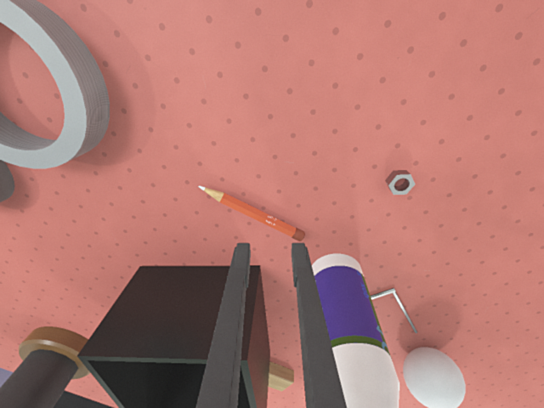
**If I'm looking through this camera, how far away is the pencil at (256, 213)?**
0.204 metres or so.

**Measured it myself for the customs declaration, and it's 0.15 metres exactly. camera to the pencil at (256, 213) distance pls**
The camera is 0.15 metres from the pencil at (256, 213).

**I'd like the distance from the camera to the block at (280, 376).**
Depth: 0.235 metres.

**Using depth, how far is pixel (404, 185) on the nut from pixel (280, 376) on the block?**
0.206 metres

